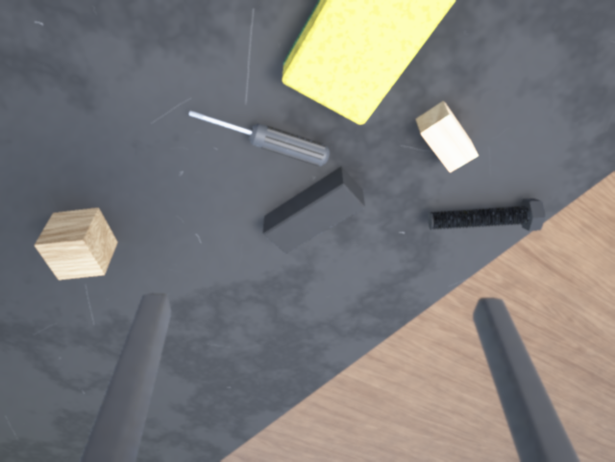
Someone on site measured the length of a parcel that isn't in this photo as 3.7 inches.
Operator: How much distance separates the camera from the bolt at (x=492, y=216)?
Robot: about 15.9 inches
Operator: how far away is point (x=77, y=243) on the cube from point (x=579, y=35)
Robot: about 15.5 inches
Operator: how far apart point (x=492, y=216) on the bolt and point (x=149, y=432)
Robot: about 21.8 inches
